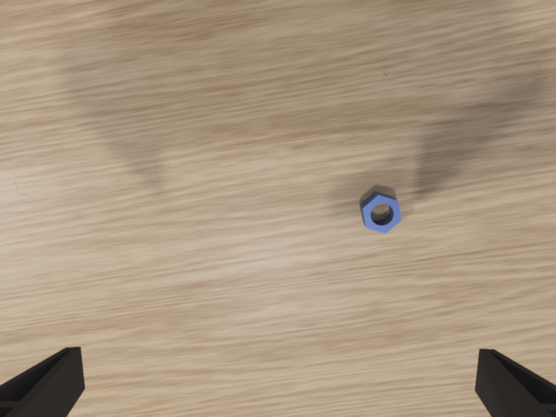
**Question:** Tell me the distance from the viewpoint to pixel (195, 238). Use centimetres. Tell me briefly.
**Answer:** I'd estimate 16.6 centimetres.

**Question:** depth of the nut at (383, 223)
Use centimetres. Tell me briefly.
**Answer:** Looks like 15.8 centimetres.

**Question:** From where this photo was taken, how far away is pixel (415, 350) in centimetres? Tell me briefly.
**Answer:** I'd say 17.6 centimetres.

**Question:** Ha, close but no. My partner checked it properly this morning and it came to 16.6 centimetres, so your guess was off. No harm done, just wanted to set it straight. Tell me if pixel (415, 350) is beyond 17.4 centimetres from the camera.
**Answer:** no

